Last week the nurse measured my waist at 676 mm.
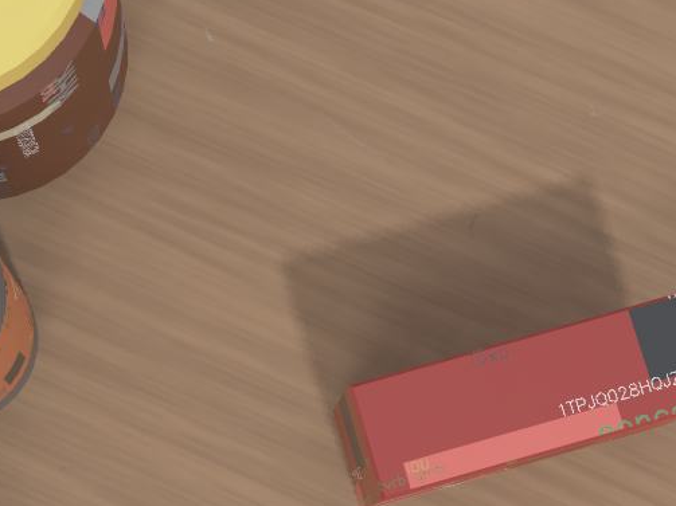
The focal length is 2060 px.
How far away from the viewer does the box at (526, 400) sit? 479 mm
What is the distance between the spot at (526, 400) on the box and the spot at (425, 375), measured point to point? 24 mm
